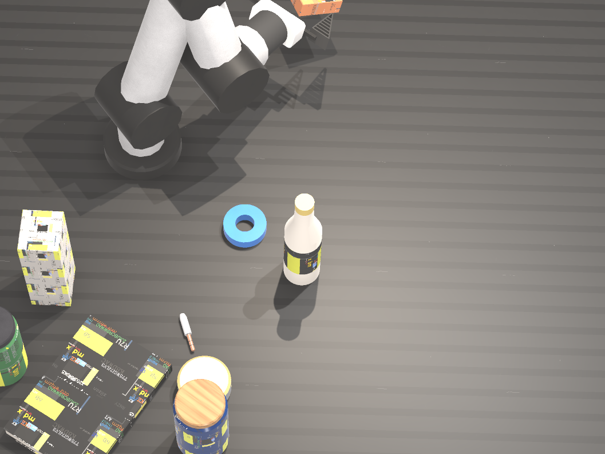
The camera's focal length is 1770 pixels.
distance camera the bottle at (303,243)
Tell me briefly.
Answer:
The camera is 2.78 metres from the bottle at (303,243).
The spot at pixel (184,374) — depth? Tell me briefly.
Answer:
2.79 metres.
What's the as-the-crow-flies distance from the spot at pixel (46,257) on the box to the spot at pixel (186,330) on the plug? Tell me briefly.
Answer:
Around 0.27 metres.
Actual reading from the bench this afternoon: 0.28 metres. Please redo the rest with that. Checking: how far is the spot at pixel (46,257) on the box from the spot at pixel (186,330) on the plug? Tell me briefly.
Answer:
It comes to 0.28 metres.
